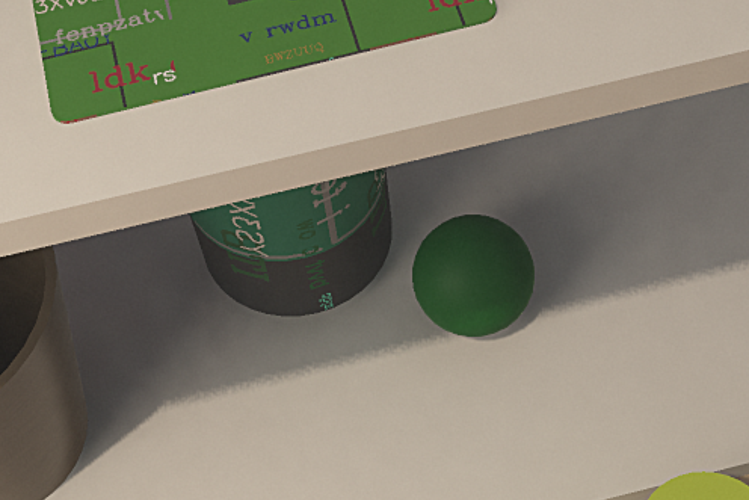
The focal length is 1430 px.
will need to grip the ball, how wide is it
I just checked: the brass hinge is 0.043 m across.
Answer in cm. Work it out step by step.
Distance ~ 45.4 cm
Endpoints: (413, 275), (533, 275)
Span in pixels = 533 - 413 = 120 px
Actual span = distance * span in pixels / focal length = 45.4 * 120 / 1430 = 3.8 cm
